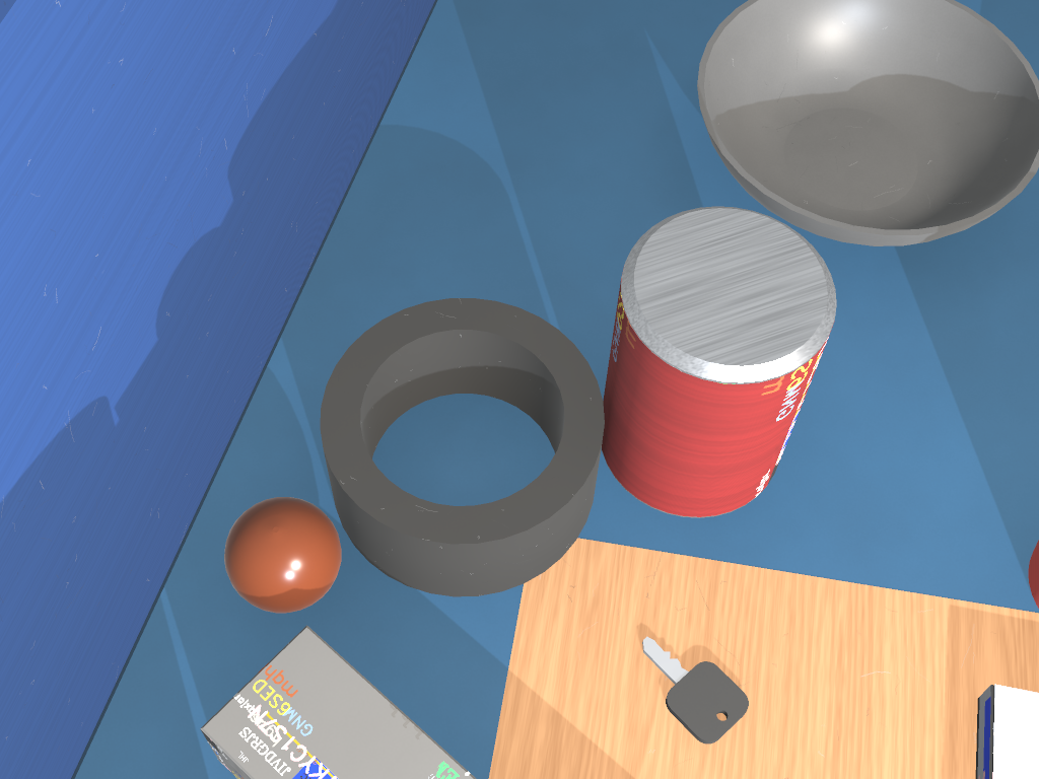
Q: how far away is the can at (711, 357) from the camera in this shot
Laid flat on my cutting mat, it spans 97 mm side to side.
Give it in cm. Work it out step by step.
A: True size = 9.7 cm, as given
Endpoints: (614, 325), (803, 397)
Apparent size = √((803 − 614)² + (397 − 325)²) = 202 px
Focal length ≈ 1360 px
Distance = focal length × true size / apparent size = 1360 × 9.7 / 202 = 65.3 cm
